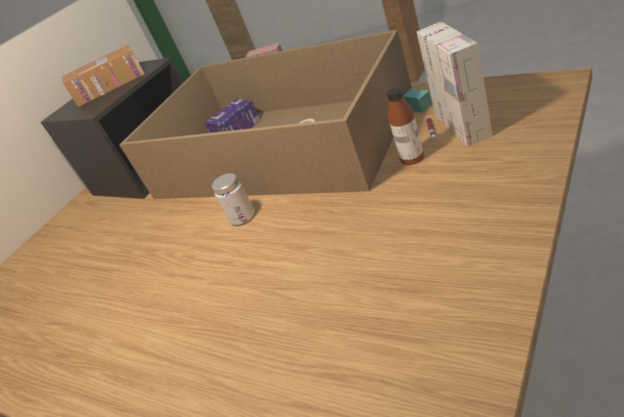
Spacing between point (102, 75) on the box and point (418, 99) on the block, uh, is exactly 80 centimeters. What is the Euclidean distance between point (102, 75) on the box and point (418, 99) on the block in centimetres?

80 centimeters.

